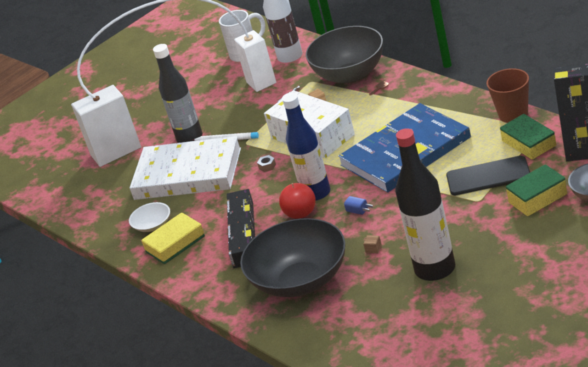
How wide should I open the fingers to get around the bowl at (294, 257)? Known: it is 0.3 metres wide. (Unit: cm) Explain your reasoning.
Actual size = 30.0 cm, as given
So the width is 30.0 cm.
